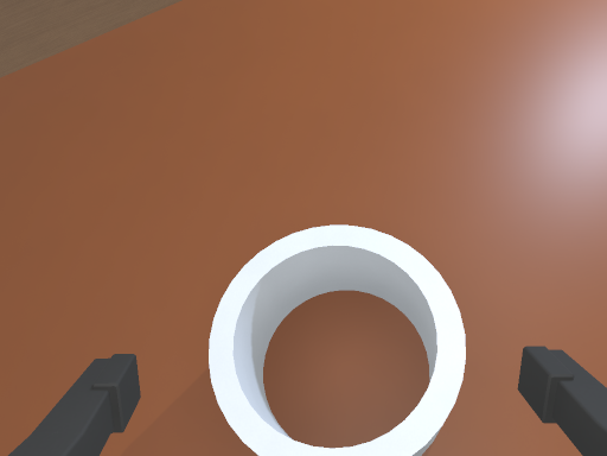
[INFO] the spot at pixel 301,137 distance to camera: 11.5 inches
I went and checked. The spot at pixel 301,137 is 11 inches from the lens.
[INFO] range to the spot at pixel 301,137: 11 inches
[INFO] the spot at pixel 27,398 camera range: 9 inches
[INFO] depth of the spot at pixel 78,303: 9.8 inches
